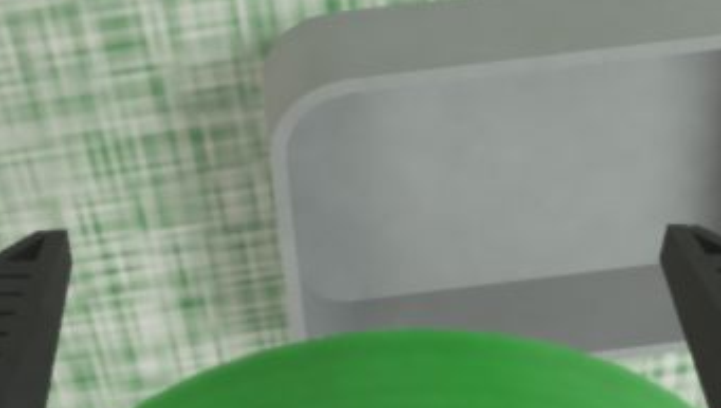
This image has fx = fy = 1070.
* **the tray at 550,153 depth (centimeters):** 29.8
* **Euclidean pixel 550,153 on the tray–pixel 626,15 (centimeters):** 5.3
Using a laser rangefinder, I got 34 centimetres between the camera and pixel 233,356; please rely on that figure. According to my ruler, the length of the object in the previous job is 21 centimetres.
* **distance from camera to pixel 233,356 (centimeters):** 34
